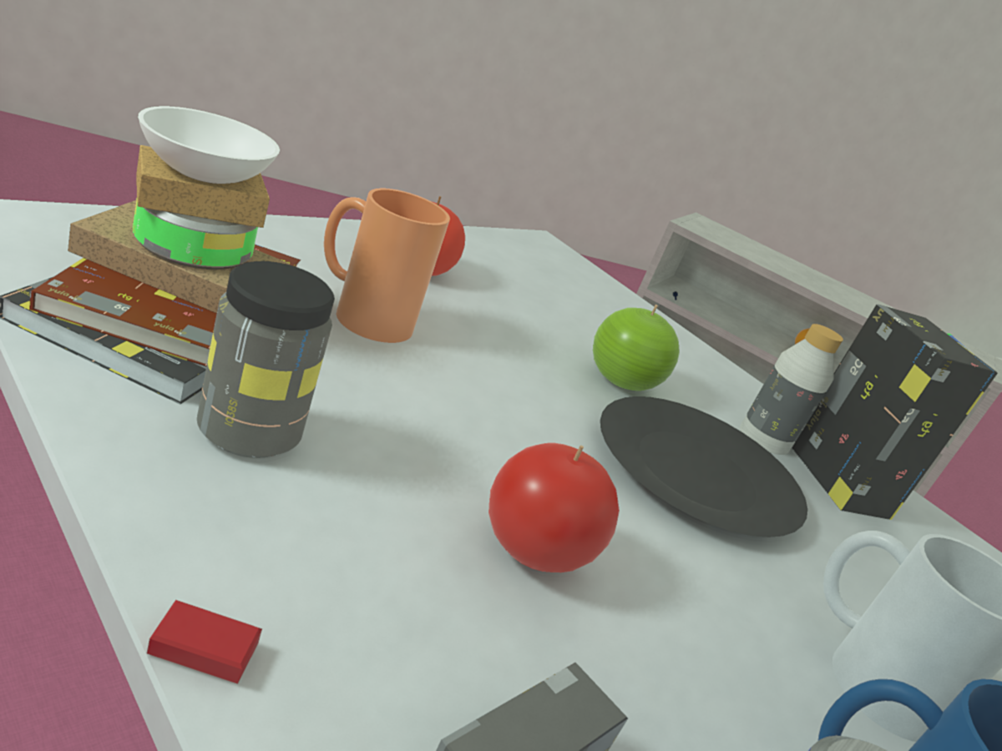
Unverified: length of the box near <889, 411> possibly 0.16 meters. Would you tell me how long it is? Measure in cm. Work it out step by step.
Depth ~ 71.6 cm
Opposite edges: (826, 491), (942, 330)
Size in the image = sqrt((942 - 826)**2 + (491 - 330)**2) = 198 px
Focal length ~ 810 px
Real size = depth * size in the image / focal length = 71.6 * 198 / 810 = 17.5 cm
